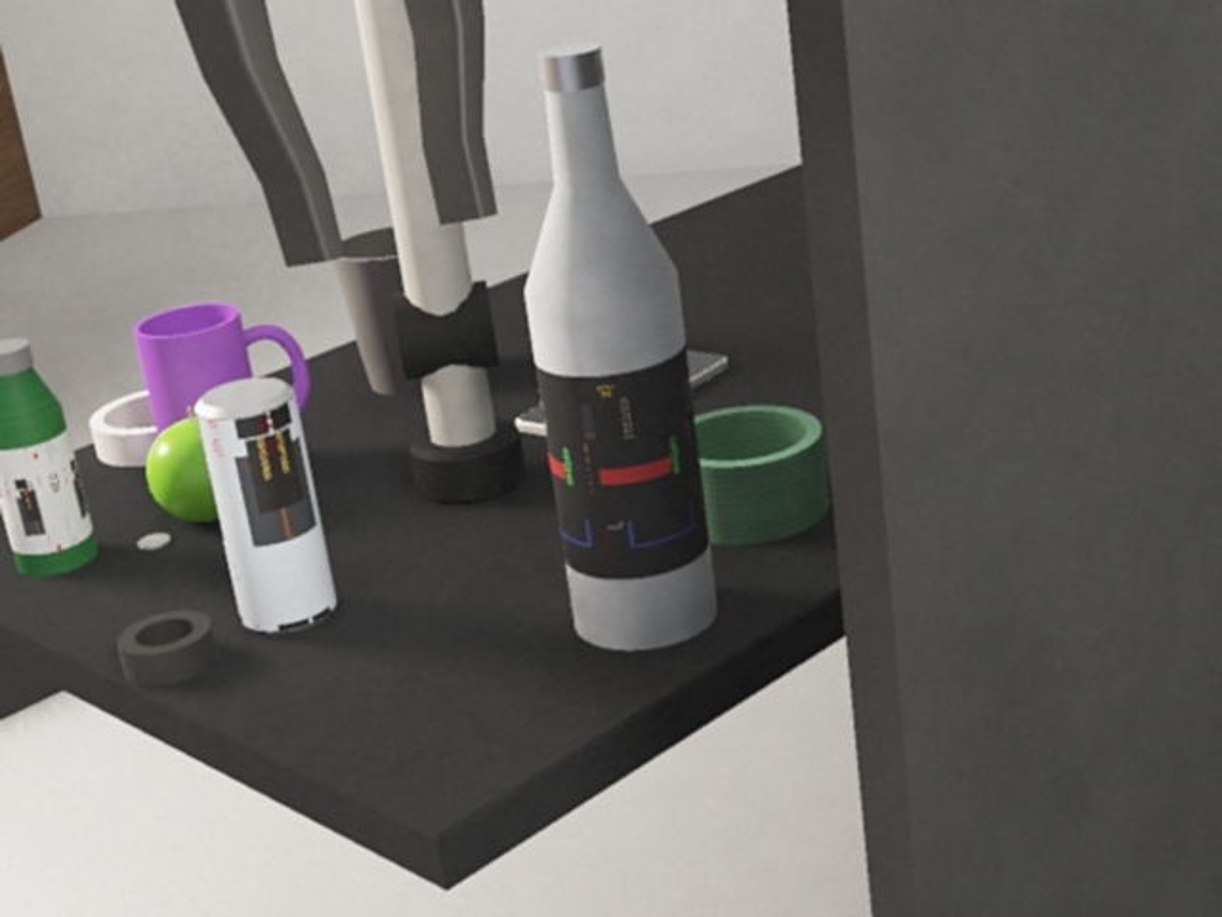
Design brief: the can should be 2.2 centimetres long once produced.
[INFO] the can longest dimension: 14 centimetres.
